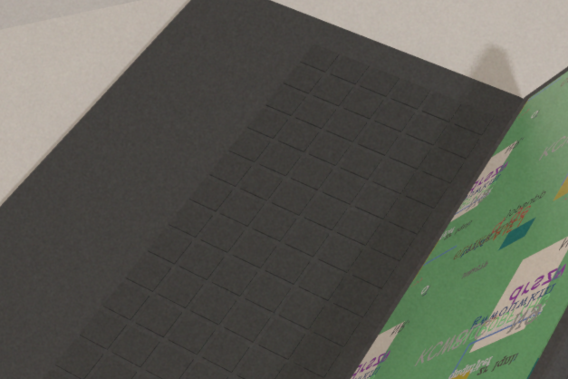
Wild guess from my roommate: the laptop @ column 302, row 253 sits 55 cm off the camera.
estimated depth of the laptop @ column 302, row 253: 62 cm
